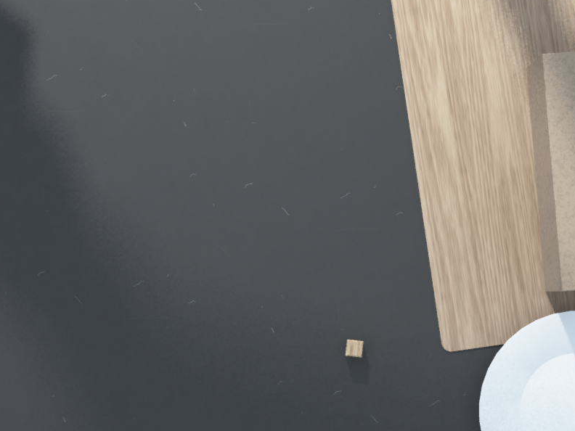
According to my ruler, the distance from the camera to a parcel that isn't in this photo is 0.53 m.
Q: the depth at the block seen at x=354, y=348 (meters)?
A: 1.5 m
